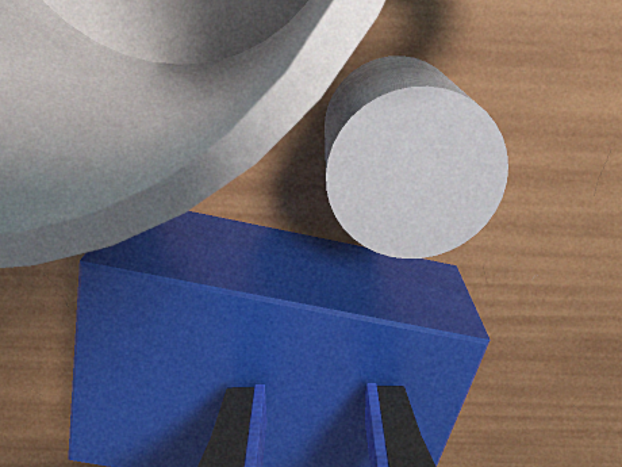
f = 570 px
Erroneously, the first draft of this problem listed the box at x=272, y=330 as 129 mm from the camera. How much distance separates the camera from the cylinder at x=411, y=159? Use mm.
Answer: The camera is 101 mm from the cylinder at x=411, y=159.
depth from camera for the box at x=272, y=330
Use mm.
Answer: It's roughly 118 mm from the lens.
